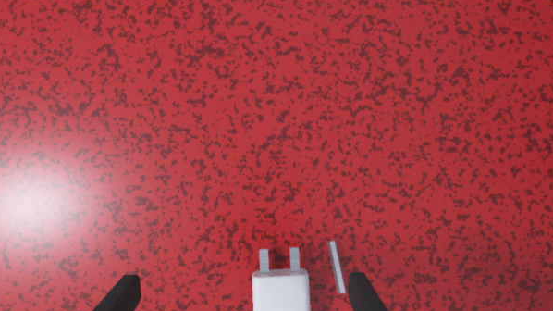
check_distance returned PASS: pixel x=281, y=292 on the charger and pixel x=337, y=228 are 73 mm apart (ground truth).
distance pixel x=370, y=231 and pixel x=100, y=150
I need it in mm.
247
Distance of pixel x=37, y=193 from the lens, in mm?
300
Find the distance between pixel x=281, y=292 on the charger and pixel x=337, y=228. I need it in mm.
73
